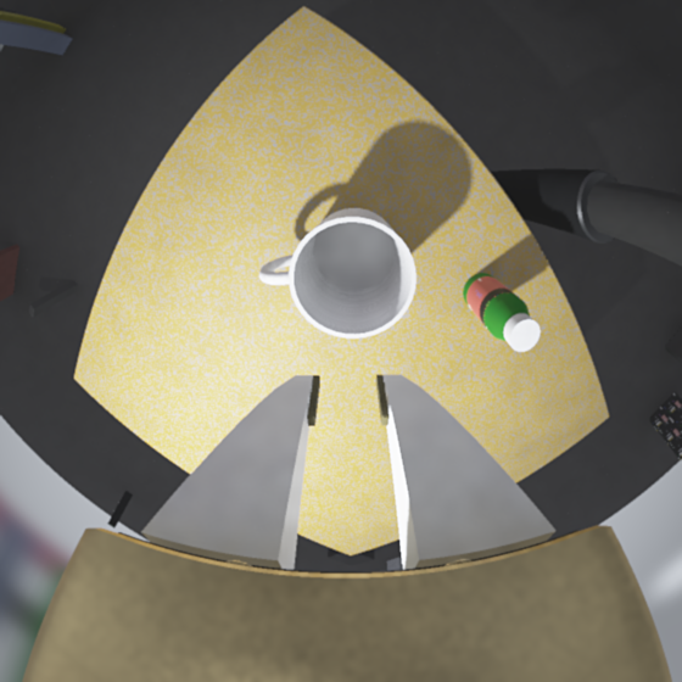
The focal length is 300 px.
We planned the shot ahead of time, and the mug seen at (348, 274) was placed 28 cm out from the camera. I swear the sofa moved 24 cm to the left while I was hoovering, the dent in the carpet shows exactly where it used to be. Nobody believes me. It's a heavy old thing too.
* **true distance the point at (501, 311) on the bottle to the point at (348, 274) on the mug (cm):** 14
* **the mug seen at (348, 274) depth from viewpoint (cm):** 28
